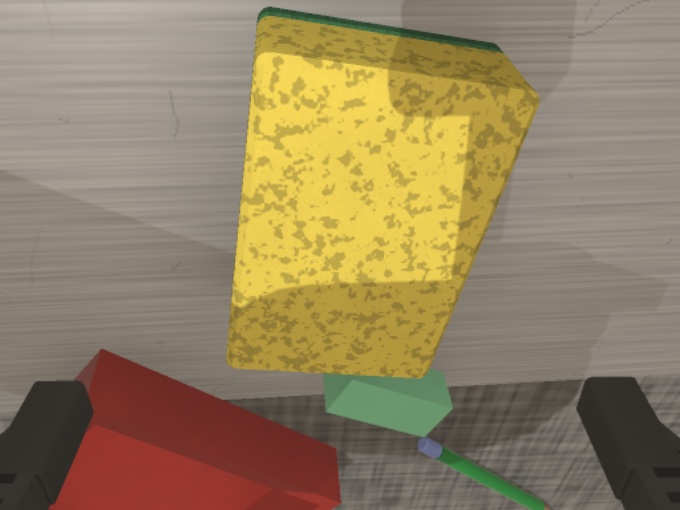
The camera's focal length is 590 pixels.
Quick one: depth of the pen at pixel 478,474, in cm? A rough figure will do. 29 centimetres.
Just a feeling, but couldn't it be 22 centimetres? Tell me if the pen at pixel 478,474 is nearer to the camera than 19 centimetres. Nope.
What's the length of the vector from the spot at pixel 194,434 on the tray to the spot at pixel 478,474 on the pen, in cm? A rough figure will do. 14 centimetres.
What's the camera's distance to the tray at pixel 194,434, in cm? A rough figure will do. 22 centimetres.
